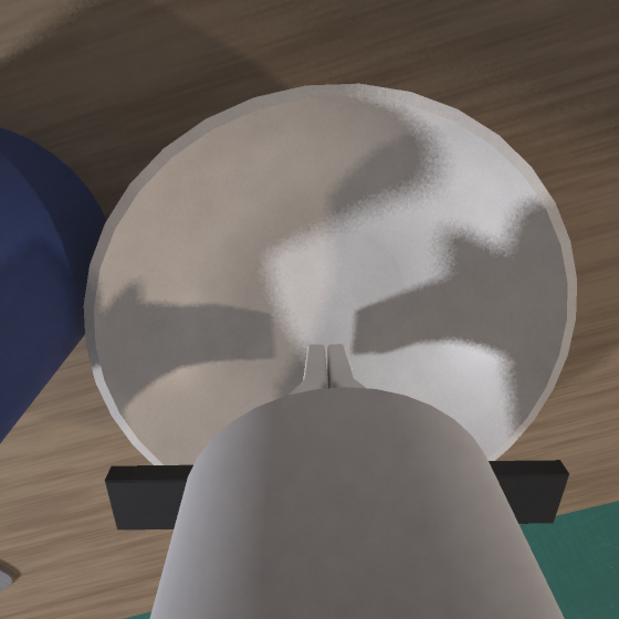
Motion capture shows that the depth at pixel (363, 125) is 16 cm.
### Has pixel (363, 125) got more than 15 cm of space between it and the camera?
Yep.

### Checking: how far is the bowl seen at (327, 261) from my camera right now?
Around 20 cm.

